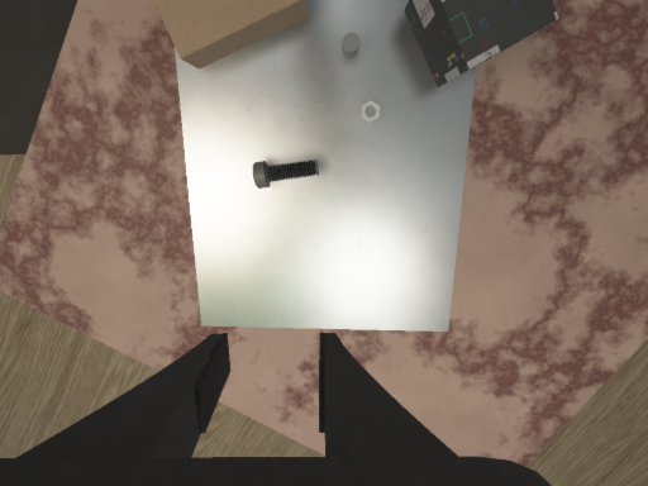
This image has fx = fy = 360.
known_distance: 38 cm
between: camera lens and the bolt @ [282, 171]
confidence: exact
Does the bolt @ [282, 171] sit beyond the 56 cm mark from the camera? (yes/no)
no
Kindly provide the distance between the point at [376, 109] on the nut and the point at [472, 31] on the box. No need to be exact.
Measured point to point, the point at [376, 109] on the nut and the point at [472, 31] on the box are 12 cm apart.
